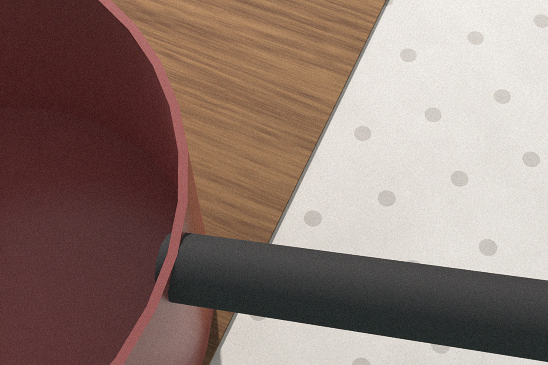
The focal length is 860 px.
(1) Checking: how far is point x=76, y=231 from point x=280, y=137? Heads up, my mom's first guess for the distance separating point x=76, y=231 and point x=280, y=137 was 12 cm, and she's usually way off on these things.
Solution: 10.2 cm
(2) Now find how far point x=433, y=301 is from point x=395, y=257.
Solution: I get 14.4 cm.
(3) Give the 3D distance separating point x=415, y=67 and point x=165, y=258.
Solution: Looks like 20.6 cm.
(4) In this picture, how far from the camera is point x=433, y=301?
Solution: Approximately 23.2 cm.
